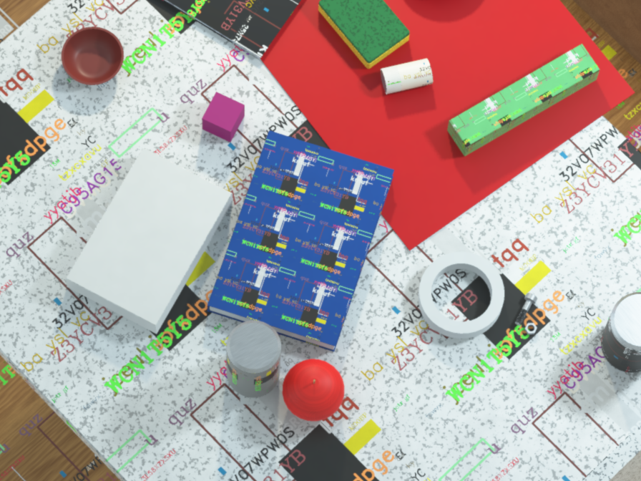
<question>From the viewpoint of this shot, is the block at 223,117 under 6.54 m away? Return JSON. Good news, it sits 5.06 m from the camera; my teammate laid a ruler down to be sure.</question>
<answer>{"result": true}</answer>
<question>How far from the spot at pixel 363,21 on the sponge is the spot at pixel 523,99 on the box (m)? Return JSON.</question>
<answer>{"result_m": 0.31}</answer>
